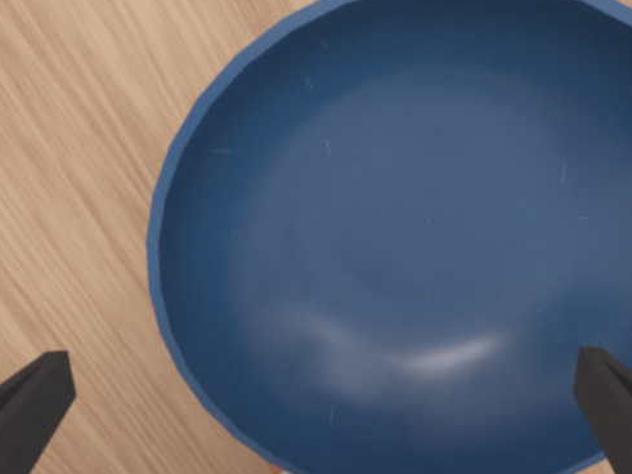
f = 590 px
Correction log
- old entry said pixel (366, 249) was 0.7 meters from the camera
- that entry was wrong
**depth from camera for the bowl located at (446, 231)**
0.179 meters

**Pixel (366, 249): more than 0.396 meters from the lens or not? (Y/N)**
N

